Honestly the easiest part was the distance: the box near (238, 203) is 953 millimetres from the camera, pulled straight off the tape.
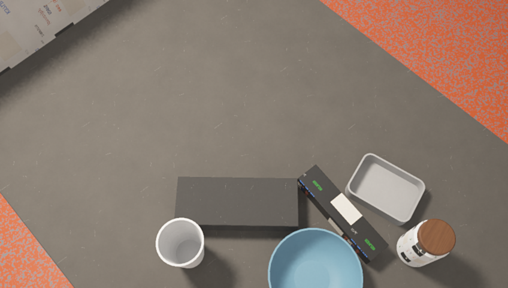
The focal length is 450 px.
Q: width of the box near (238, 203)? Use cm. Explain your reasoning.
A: Depth ≈ 95.3 cm (given)
Edges: (236, 229), (237, 177)
Size in pixels = √((237 − 236)² + (229 − 177)²) = 52 px
Real size = depth × size in pixels ÷ focal length = 95.3 × 52 ÷ 450 = 11.0 cm
